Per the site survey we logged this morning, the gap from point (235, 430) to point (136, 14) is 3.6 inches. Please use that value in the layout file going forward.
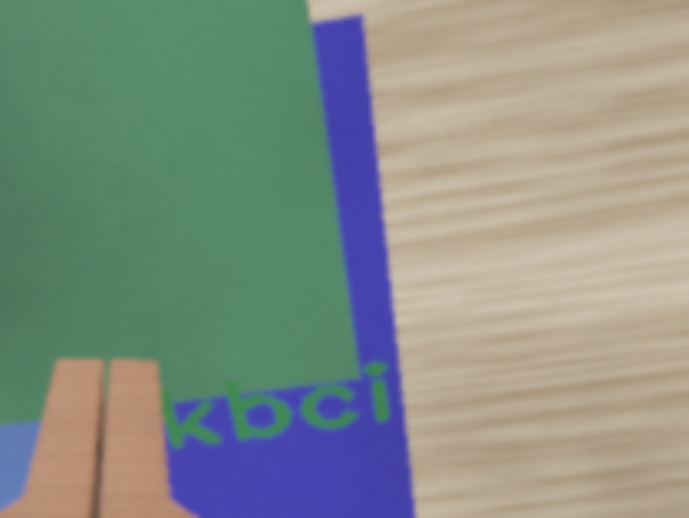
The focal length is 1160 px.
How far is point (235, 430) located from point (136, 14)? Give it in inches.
According to the information above, 3.6 inches.
